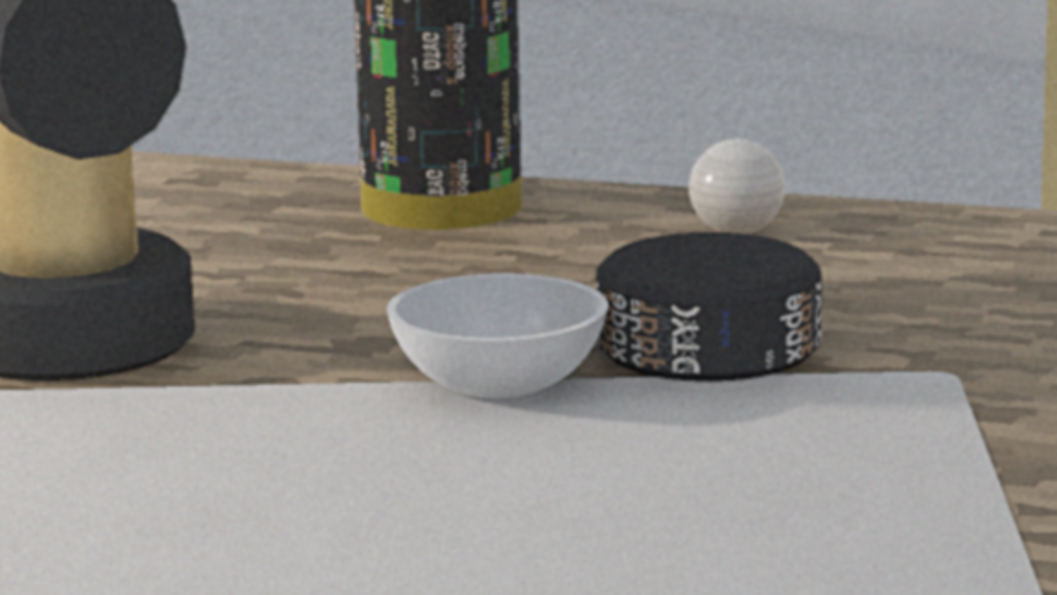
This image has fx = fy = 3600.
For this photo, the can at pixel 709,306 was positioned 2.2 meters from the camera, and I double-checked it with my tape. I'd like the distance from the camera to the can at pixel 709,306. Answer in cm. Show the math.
Distance from the camera: about 220.0 cm (your figure)
There's nothing to calculate: the depth is 220.0 cm.
